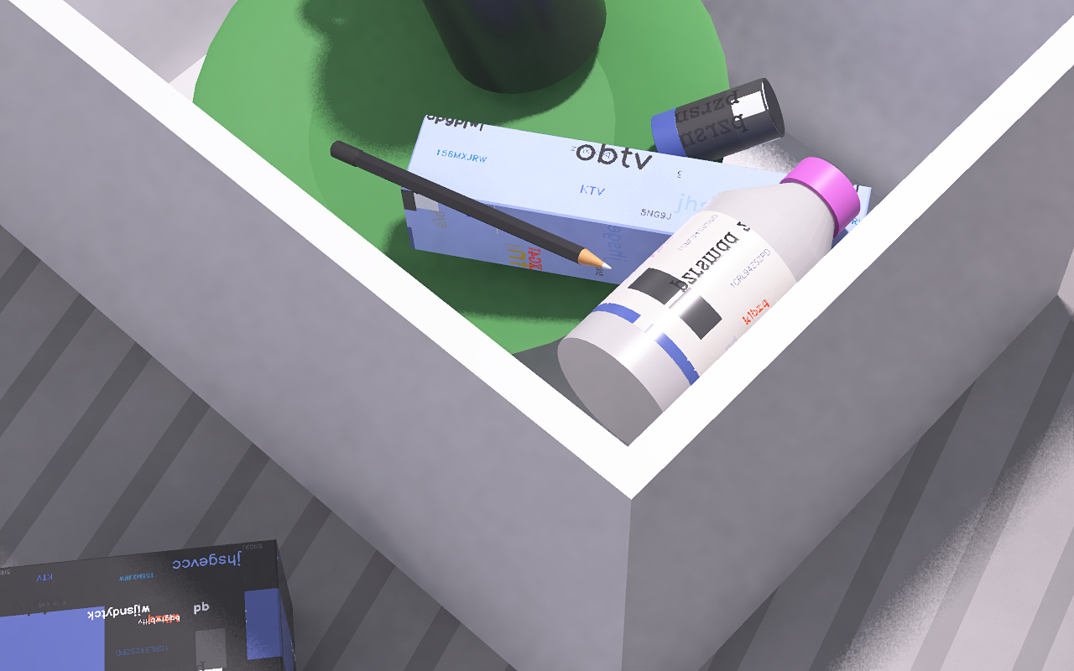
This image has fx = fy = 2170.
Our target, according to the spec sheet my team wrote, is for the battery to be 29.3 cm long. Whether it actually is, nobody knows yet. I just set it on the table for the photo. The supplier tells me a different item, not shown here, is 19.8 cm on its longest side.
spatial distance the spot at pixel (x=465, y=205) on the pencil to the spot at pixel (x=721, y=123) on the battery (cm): 11.7
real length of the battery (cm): 5.3
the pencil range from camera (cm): 85
